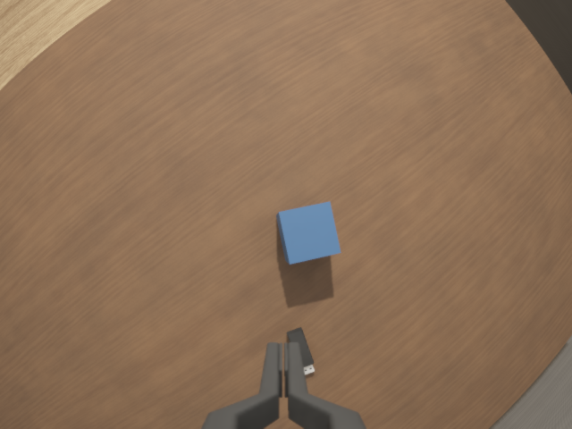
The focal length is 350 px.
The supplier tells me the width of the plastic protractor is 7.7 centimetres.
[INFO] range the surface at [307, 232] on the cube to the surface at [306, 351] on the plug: 8.5 centimetres
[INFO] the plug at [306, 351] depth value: 22.4 centimetres
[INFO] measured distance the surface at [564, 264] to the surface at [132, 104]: 40.6 centimetres
